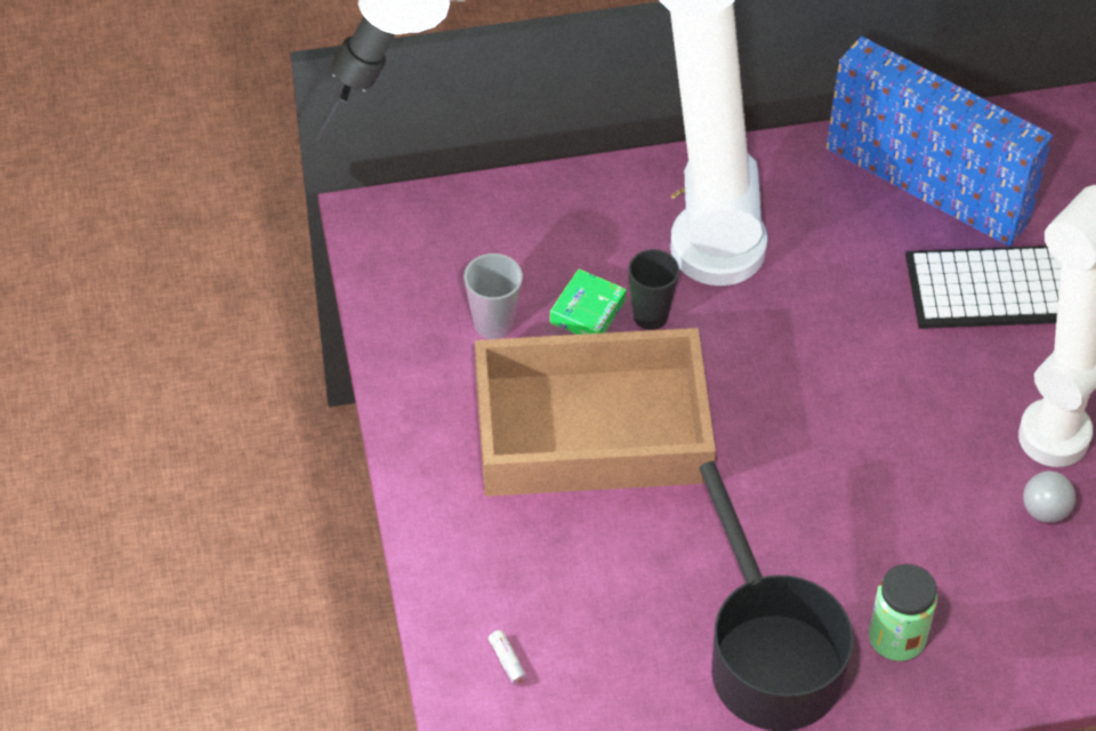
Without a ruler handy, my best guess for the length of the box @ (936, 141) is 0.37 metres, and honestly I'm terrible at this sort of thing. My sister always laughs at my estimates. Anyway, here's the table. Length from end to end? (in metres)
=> 0.32
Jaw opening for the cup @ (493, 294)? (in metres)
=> 0.07
